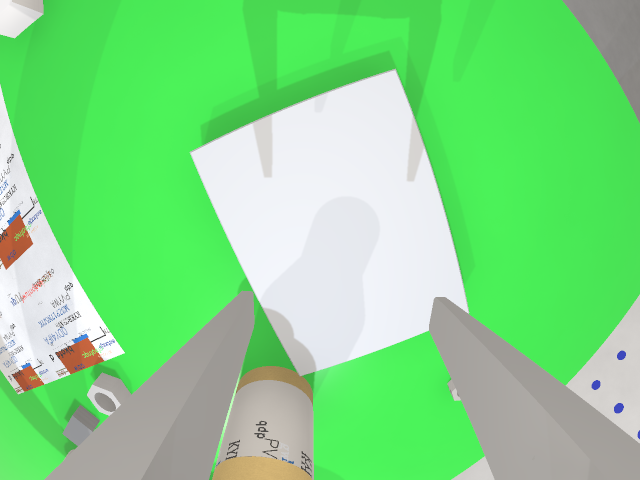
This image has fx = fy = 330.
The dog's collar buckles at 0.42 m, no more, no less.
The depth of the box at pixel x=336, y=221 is 0.16 m.
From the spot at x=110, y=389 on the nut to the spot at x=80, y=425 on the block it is 0.083 m.
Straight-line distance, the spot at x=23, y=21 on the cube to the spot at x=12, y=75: 0.042 m.
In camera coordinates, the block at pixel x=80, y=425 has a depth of 0.211 m.
